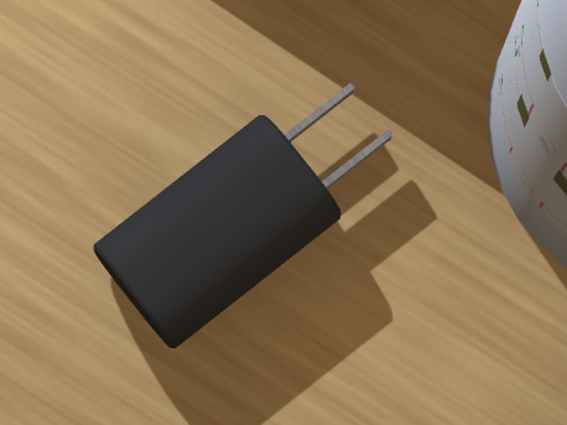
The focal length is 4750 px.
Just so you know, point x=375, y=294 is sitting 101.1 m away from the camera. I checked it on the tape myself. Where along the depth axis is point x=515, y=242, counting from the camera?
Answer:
Depth: 101.3 centimeters.
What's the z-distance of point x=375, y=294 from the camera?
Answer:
It looks closer to 101.1 centimeters, so I'd double-check that 101.1 m.
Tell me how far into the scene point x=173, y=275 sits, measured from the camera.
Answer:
I'd say 98.8 centimeters.
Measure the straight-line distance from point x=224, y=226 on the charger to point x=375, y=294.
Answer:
Roughly 4.1 centimeters.
